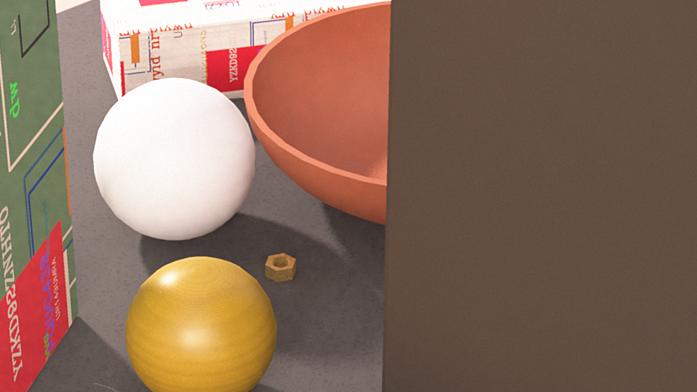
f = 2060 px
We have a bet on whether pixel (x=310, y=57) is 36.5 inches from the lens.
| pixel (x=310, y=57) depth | 31.1 inches. |
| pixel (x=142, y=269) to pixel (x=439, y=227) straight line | 9.2 inches. |
